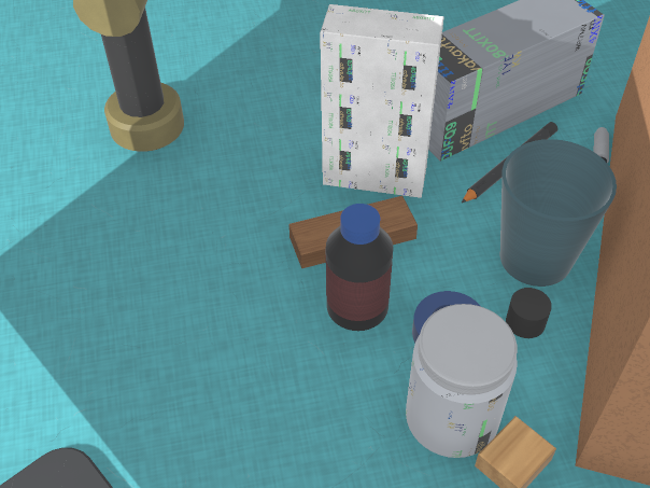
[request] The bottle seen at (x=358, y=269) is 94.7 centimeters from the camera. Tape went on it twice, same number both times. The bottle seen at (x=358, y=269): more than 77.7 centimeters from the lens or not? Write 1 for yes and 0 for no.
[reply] 1
